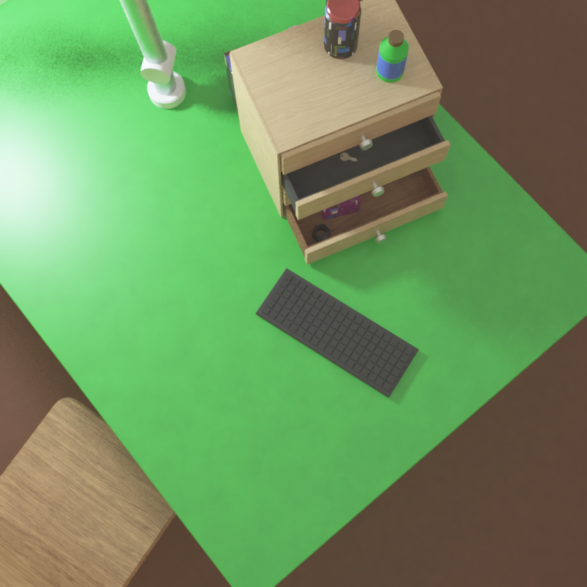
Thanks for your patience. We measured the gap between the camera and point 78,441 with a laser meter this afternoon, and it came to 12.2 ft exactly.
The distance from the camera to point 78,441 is 12.2 ft.
